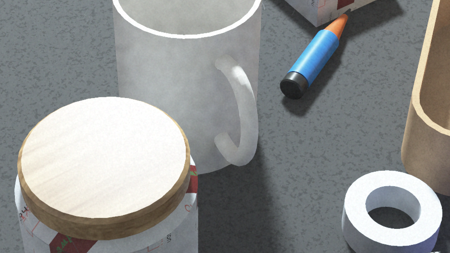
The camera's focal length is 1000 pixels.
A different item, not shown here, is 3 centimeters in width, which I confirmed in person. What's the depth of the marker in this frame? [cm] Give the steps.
Actual size ~ 1.7 cm
Opposite edges: (308, 45), (328, 60)
Size in pixels = sqrt((328 - 308)**2 + (60 - 45)**2) = 25 px
Depth = focal length * actual size / size in pixels = 1000 * 1.7 / 25 = 68.0 cm
